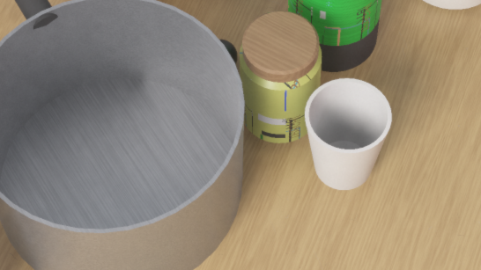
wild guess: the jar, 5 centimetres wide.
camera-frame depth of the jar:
101 centimetres.
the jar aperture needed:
6 centimetres.
